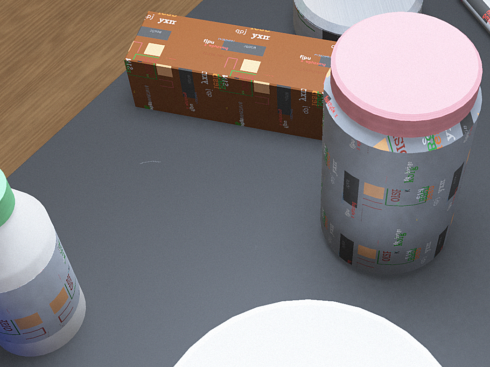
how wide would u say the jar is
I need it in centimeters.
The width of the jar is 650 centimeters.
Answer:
Roughly 6.9 centimeters. The 650 centimeters figure must have the wrong number or unit.
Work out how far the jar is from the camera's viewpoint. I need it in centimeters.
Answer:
35.9 centimeters
